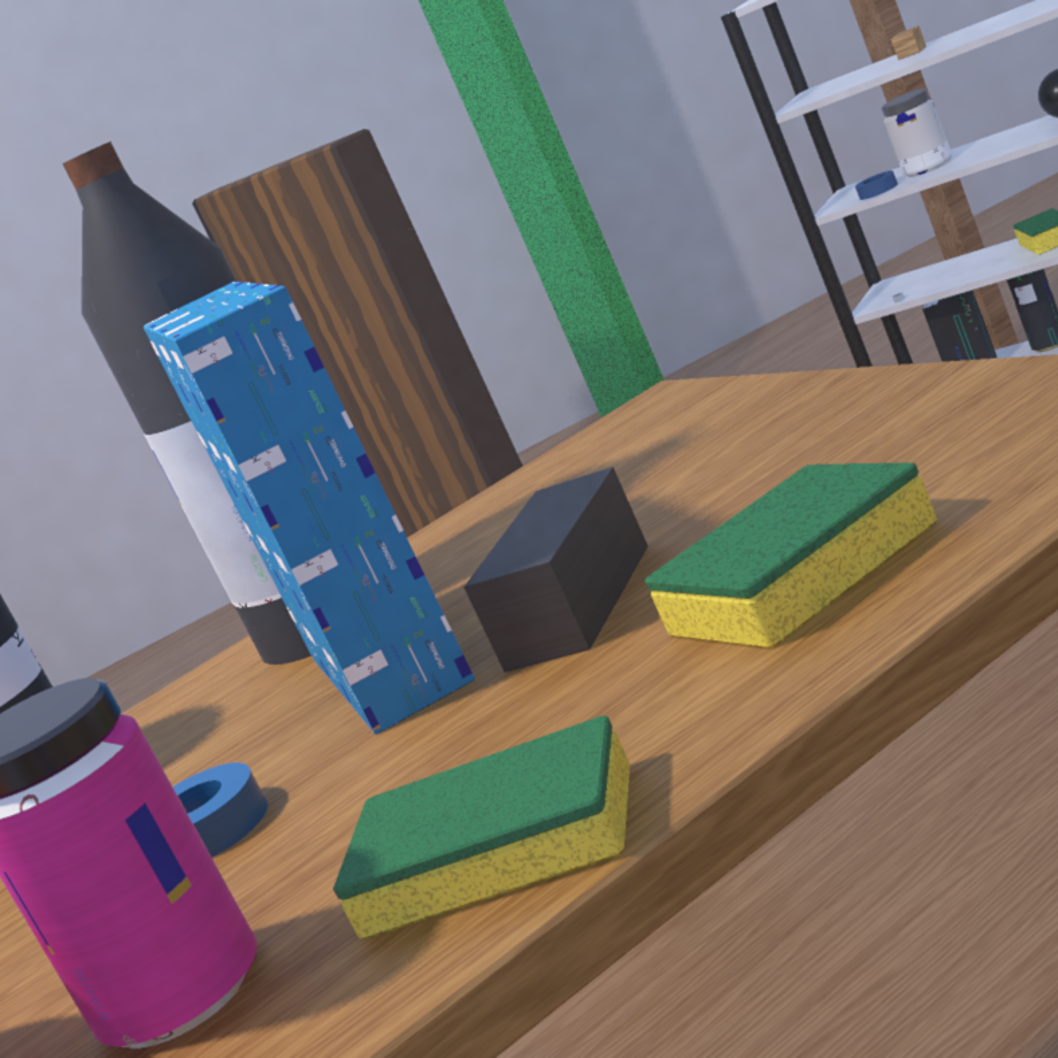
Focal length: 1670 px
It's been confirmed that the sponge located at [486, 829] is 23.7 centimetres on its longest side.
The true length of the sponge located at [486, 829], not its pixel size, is 23.7 centimetres.
